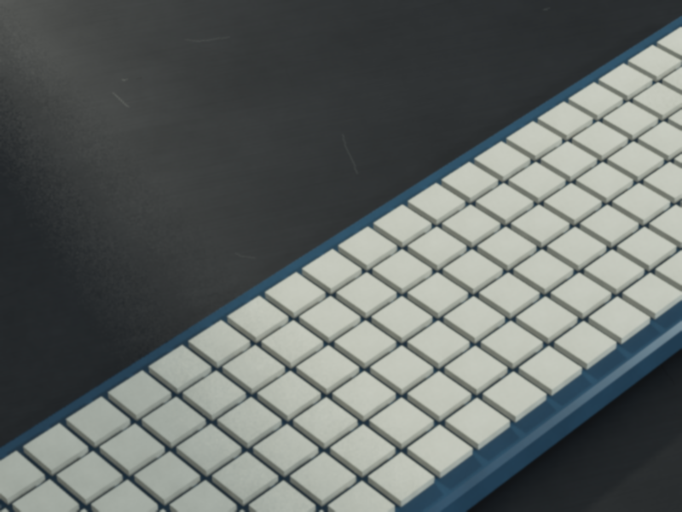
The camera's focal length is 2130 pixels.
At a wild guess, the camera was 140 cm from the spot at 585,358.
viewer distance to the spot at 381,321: 78.9 cm
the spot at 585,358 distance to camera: 77.1 cm
